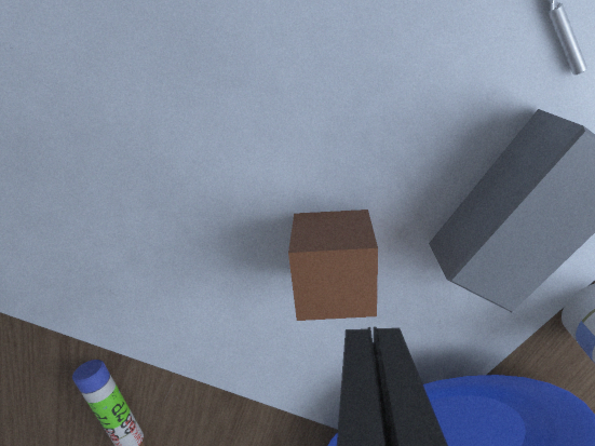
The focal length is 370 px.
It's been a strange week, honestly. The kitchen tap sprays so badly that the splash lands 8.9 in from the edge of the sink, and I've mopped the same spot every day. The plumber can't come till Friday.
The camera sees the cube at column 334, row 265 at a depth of 6.2 in.
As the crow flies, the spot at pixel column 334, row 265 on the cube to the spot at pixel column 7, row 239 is 6.8 in.
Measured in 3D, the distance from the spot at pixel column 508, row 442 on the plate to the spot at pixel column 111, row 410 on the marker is 11.3 in.
